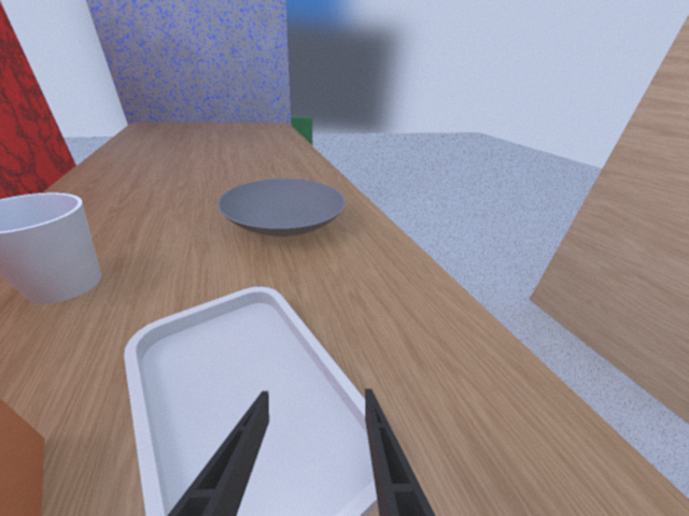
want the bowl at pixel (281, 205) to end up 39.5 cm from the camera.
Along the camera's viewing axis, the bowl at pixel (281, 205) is 49.1 cm out.
